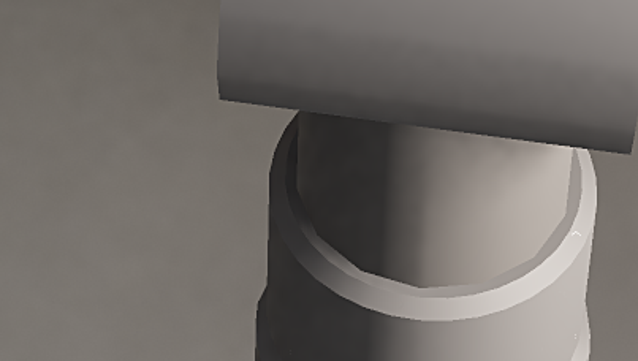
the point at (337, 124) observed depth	801 mm
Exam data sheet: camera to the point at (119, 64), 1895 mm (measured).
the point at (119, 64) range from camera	1895 mm
